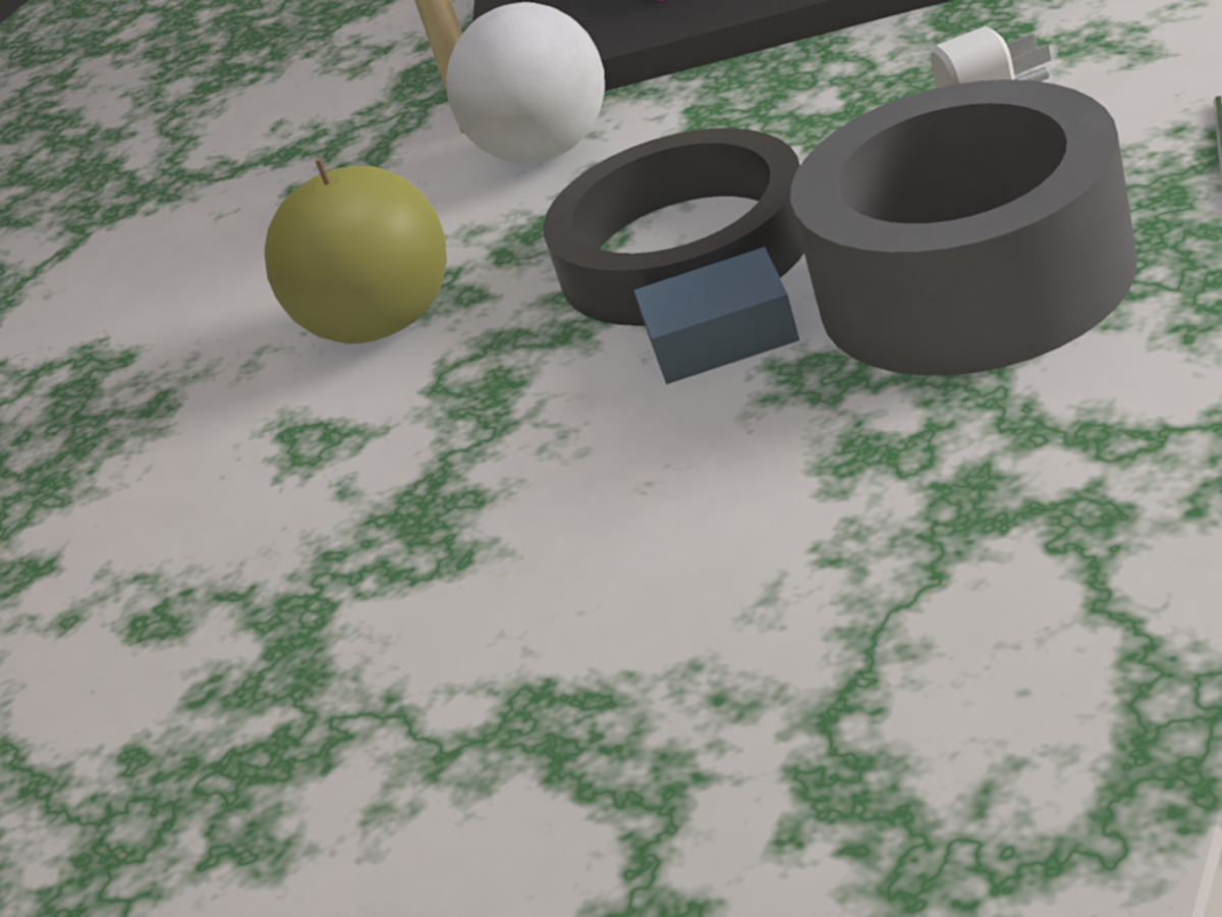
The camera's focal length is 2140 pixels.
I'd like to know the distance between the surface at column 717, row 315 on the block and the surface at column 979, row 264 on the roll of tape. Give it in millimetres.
98
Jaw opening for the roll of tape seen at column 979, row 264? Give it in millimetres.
105
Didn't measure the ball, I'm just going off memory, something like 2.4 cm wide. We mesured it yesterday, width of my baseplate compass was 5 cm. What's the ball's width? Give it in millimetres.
64
